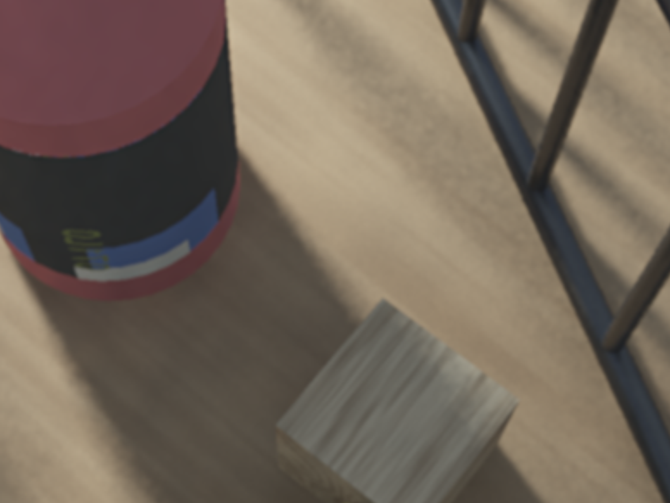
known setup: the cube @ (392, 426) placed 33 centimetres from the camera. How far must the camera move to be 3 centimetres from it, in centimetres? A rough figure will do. 30 centimetres
